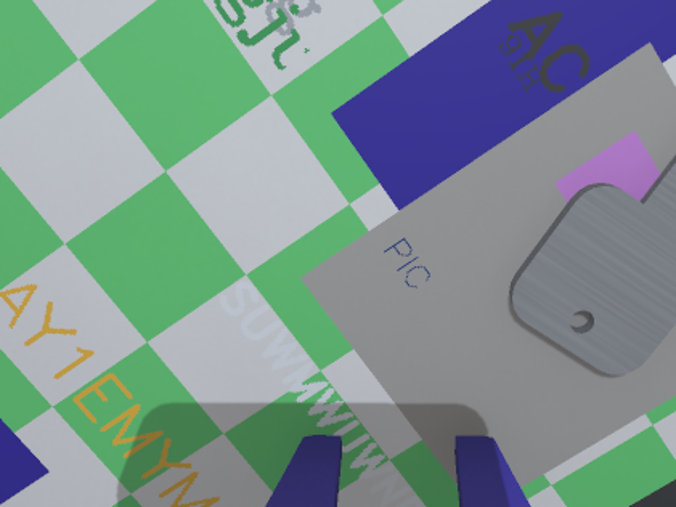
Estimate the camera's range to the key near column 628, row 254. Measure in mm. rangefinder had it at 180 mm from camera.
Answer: 180 mm
